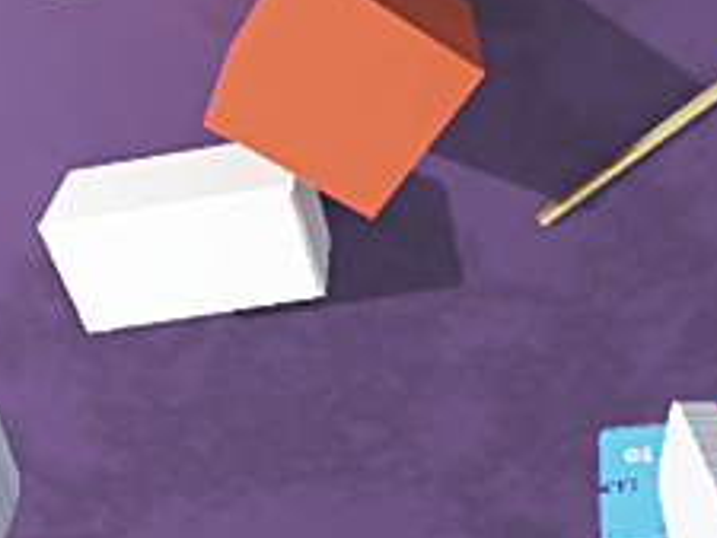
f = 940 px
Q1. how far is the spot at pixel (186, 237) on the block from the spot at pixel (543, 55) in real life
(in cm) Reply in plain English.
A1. Measured point to point, the spot at pixel (186, 237) on the block and the spot at pixel (543, 55) are 9cm apart.

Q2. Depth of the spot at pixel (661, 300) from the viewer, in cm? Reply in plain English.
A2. Seen from the camera, the spot at pixel (661, 300) lies at a depth of 25.2cm.

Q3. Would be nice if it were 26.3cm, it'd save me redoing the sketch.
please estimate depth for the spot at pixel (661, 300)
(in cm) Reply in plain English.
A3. The distance between the lens and the spot at pixel (661, 300) is 25.2cm.

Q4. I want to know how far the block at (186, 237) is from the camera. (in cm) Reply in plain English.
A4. The distance between the lens and the block at (186, 237) is 21.1cm.

